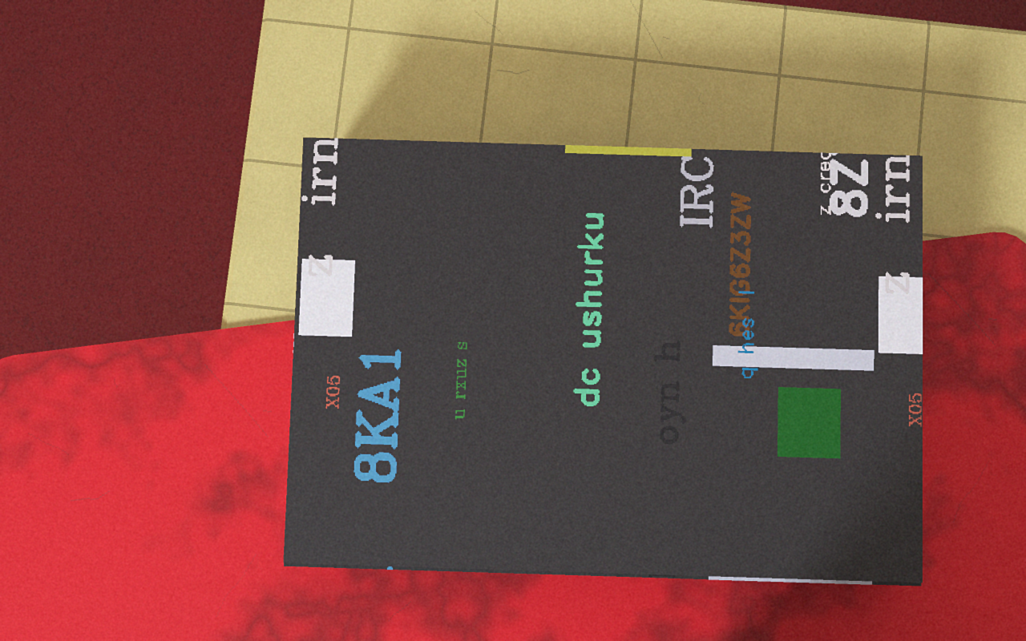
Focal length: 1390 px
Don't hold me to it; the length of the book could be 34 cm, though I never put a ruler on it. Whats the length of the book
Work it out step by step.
Depth ≈ 40.7 cm
Edge pixels: (293, 351), (921, 370)
Size in the image = √((921 − 293)² + (370 − 351)²) = 628 px
True size = depth × size in the image / focal length = 40.7 × 628 / 1390 = 18.4 cm
